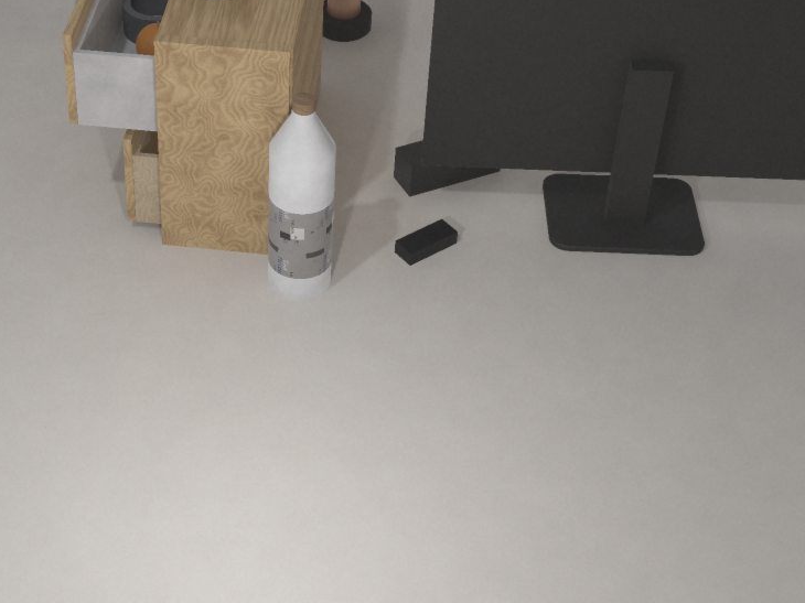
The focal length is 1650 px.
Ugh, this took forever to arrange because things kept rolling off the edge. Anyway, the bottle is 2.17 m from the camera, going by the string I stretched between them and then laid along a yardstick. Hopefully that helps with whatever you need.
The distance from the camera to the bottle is 2.17 m.
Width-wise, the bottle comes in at 0.08 m.
